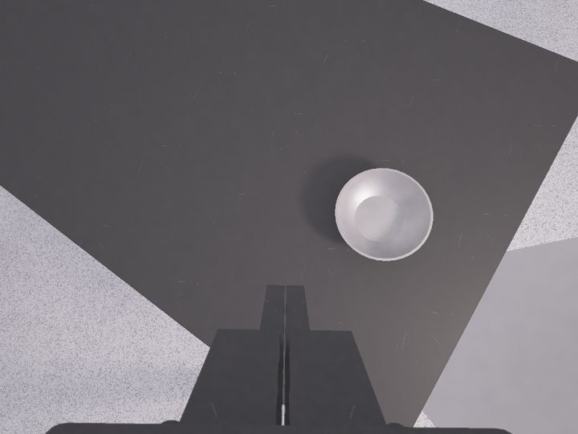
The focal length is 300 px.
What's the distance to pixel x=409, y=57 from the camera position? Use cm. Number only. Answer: 49.7
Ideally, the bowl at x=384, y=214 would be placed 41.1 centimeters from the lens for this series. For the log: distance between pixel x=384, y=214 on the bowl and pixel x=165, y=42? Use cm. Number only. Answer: 49.1
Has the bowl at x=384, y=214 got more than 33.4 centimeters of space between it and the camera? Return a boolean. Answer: True
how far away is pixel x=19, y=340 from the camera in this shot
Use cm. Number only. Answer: 137.5
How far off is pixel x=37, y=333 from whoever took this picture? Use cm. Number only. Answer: 137.4
